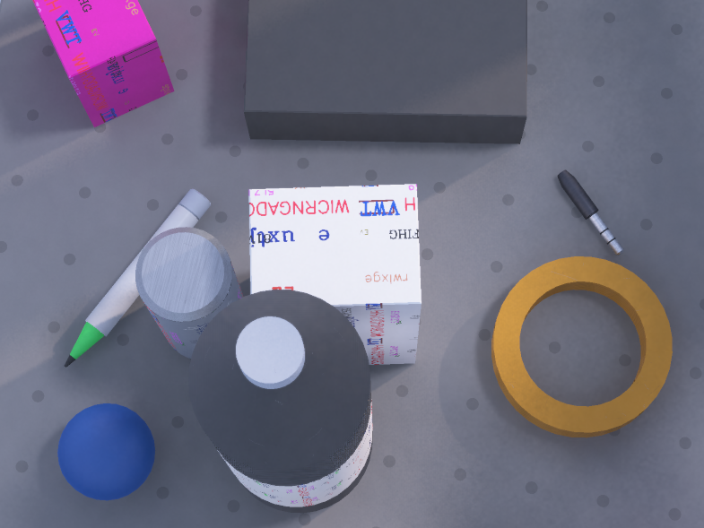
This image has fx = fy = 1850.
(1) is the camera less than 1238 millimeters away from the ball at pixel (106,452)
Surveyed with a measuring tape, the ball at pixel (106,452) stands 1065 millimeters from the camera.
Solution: Yes.
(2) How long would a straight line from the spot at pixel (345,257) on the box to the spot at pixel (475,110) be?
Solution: Approx. 188 millimeters.
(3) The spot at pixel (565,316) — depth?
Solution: Approx. 1135 millimeters.
